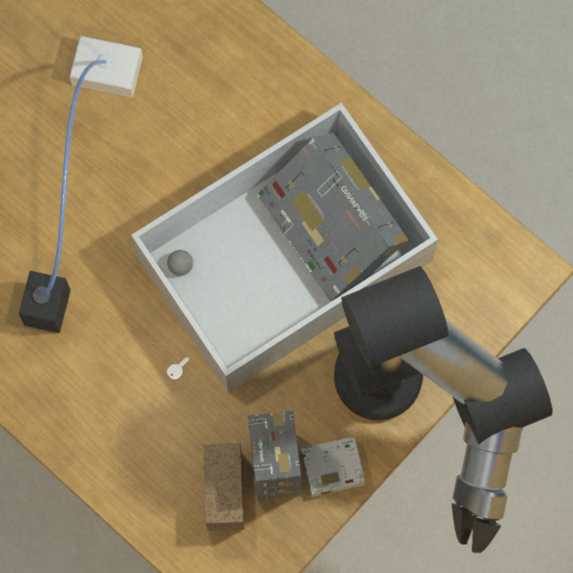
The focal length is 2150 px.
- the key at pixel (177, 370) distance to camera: 3.3 m.
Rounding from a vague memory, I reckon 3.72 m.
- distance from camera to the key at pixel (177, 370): 3.3 m.
